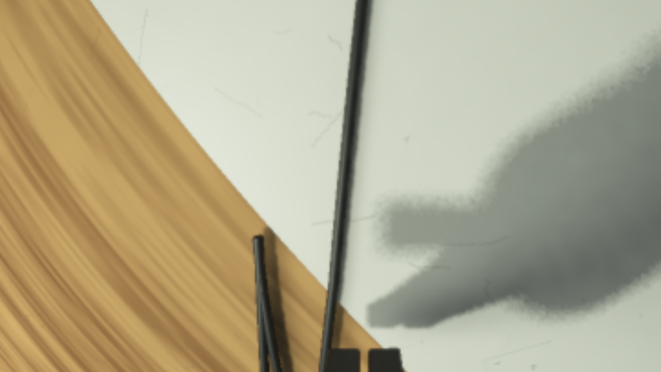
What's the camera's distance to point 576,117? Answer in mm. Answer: About 119 millimeters
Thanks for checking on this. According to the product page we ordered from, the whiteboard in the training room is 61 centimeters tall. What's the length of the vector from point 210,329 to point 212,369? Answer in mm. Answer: About 18 millimeters
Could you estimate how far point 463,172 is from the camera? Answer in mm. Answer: About 127 millimeters
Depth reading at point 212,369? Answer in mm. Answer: About 157 millimeters
